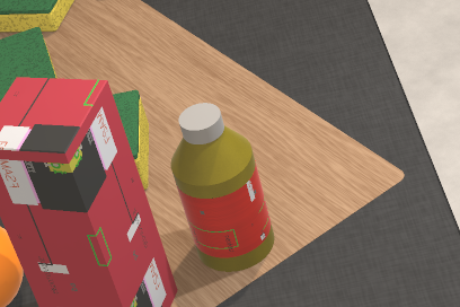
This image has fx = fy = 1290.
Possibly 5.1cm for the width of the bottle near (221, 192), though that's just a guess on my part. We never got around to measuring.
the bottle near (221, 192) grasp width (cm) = 5.8
